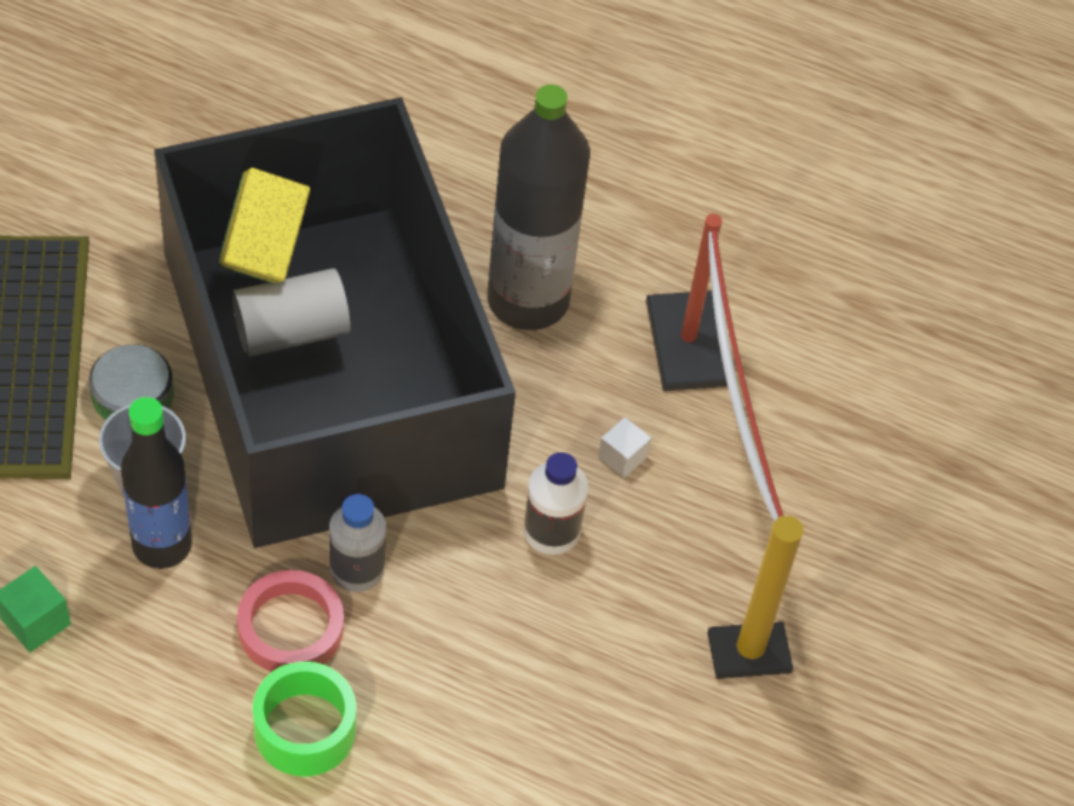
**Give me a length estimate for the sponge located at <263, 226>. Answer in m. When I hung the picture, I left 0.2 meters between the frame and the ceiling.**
0.1 meters

